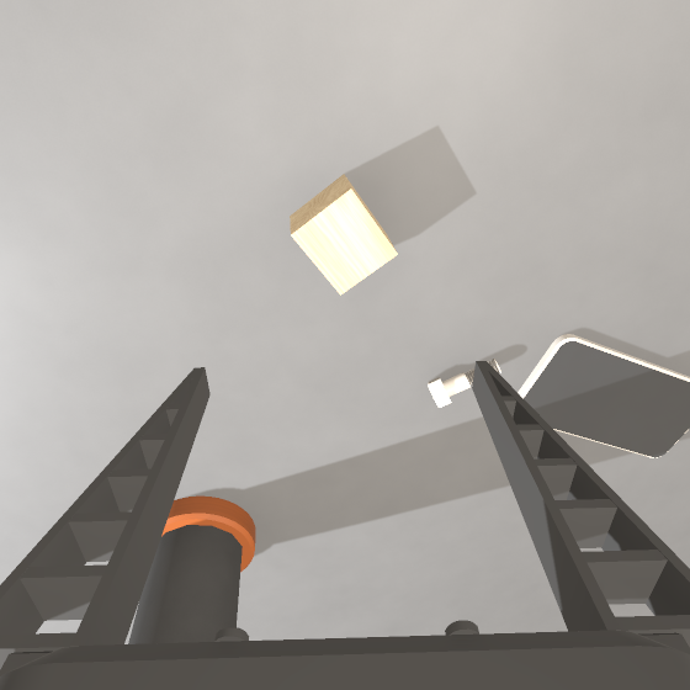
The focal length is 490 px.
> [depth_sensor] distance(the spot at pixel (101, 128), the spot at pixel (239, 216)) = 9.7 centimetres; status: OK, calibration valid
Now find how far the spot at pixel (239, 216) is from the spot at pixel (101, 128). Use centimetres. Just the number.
9.7
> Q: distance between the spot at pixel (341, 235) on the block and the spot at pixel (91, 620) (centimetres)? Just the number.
25.2
